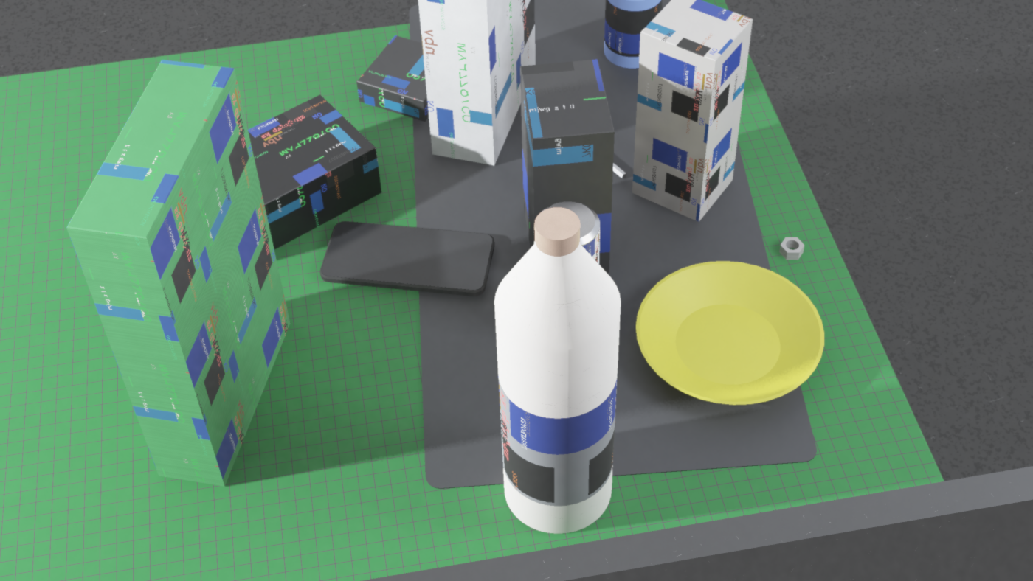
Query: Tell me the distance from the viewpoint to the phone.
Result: ~4.4 feet
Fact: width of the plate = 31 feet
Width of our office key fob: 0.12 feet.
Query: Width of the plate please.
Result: 31 feet can't be right. It looks like about 0.5 feet.
